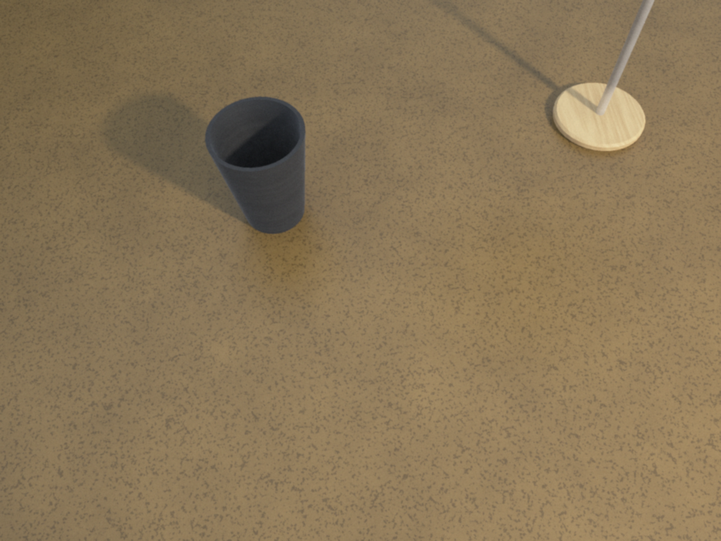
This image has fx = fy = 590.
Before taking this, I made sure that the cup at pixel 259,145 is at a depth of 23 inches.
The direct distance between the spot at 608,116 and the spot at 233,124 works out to 16.2 inches.
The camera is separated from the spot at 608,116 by 25.9 inches.
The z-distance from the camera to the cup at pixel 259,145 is 23 inches.
